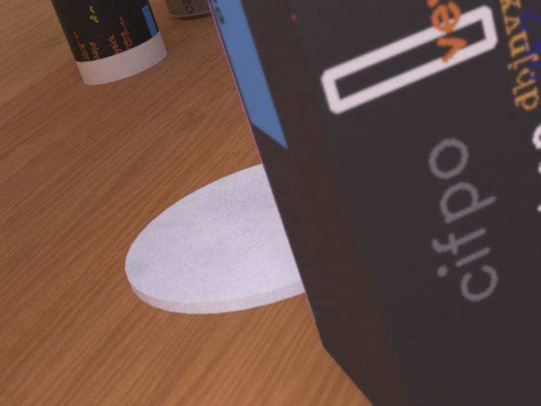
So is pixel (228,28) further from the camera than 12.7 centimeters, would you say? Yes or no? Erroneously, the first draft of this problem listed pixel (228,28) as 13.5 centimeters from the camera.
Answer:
yes
